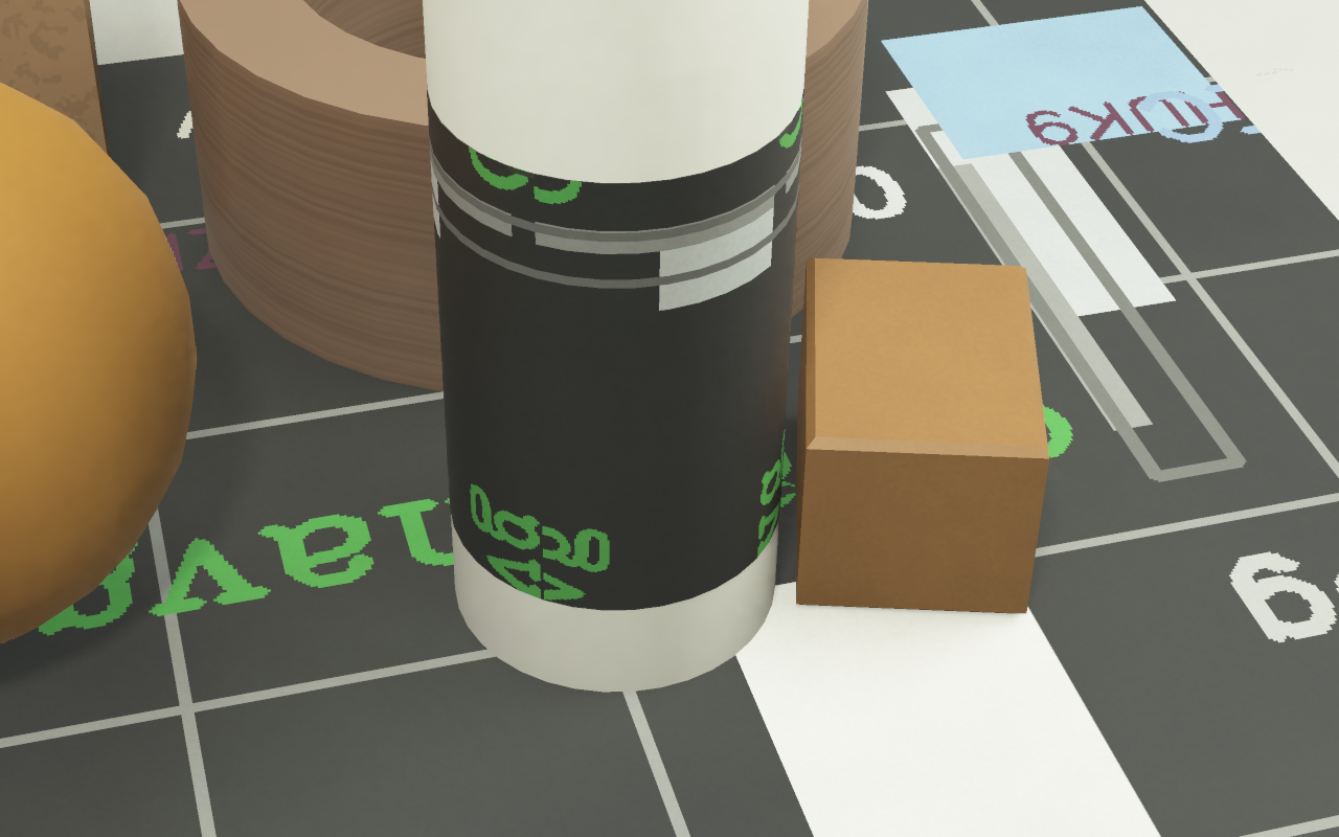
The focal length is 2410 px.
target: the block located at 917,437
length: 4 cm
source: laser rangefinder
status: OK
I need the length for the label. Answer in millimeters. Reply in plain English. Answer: The overall length of the block located at 917,437 works out to 40mm.
